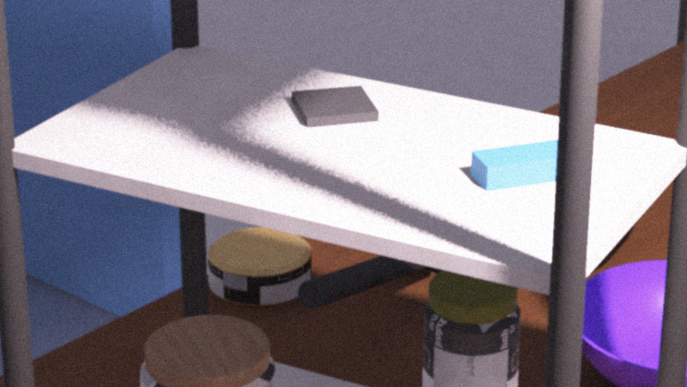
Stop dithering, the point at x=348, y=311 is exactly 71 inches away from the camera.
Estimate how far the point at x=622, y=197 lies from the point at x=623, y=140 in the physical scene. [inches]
4.1 inches

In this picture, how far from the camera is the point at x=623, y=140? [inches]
55.3 inches from the camera.

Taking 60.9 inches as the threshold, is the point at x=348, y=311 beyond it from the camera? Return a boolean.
True

